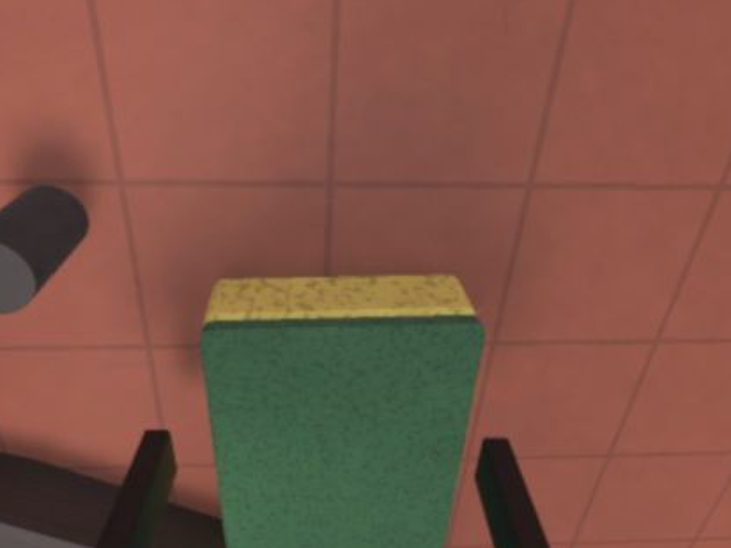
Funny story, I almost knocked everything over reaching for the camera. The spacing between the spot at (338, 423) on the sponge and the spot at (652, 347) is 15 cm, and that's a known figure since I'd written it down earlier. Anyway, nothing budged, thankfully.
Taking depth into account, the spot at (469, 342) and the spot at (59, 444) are 19.7 cm apart.
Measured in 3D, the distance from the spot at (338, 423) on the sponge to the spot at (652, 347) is 15 cm.
